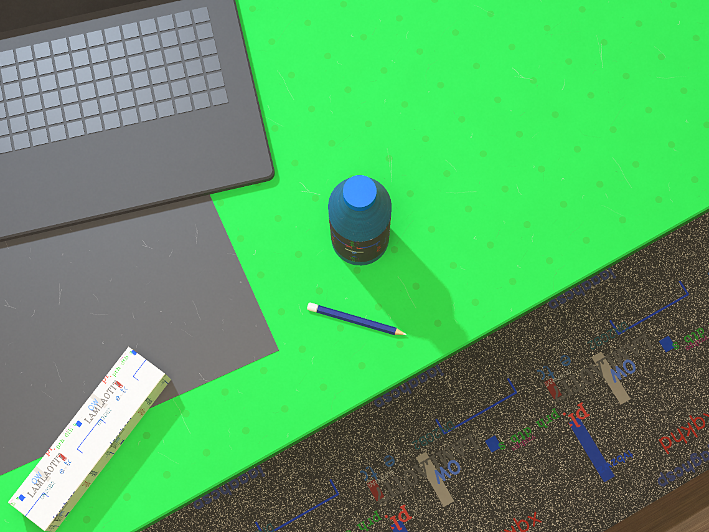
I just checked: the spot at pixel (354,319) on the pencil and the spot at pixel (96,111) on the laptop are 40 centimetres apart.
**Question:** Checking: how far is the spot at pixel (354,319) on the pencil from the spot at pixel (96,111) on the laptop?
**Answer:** 40 centimetres

